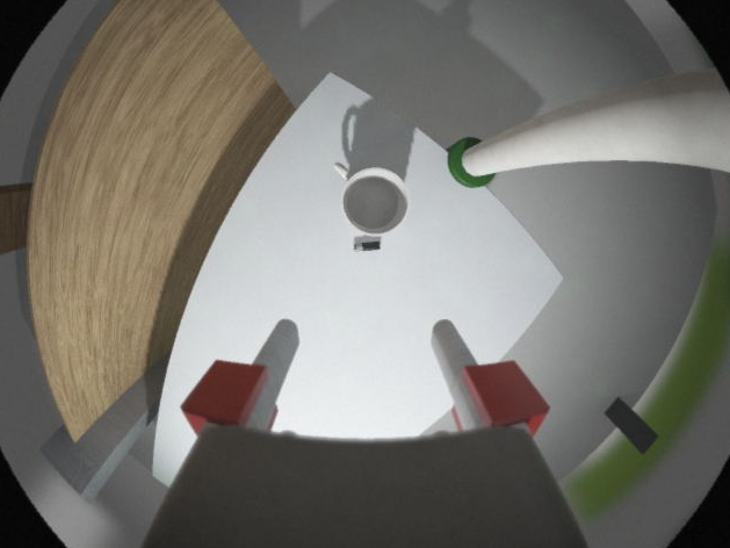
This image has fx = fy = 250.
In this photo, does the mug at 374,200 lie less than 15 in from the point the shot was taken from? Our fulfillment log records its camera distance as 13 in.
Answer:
Yep.
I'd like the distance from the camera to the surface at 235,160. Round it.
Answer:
24 in.
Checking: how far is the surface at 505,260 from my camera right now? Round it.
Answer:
14 in.
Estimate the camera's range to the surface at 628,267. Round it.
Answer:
39 in.
